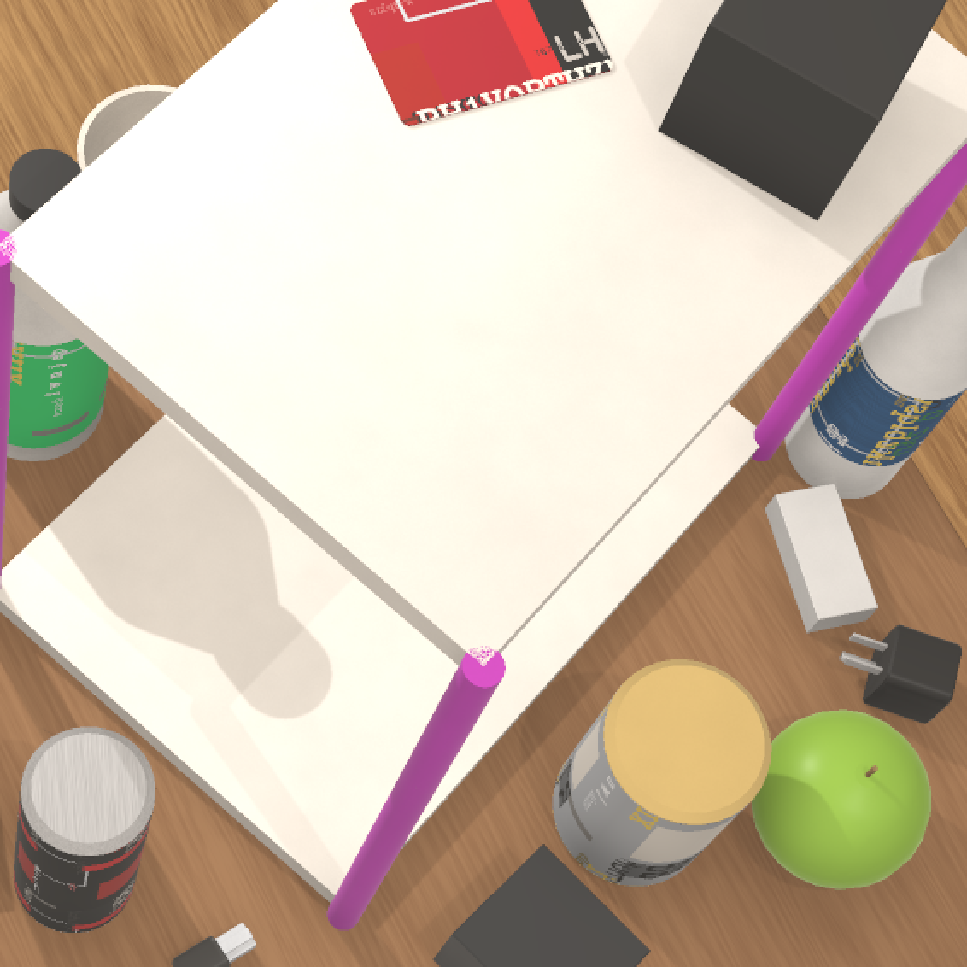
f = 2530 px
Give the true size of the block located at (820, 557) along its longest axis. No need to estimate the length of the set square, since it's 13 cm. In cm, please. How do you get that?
Depth ≈ 122.9 cm
Edge pixels: (799, 490), (843, 625)
Size in the image = √((843 − 799)² + (625 − 490)²) = 142 px
Physical size = depth × size in the image ÷ focal length = 122.9 × 142 ÷ 2530 = 6.9 cm
